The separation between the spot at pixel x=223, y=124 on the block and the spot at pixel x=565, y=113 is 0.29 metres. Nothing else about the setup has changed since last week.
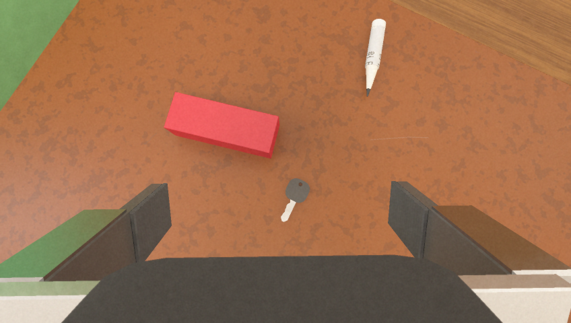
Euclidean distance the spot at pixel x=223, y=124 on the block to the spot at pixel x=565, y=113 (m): 0.29
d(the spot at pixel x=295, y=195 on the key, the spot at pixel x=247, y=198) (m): 0.04
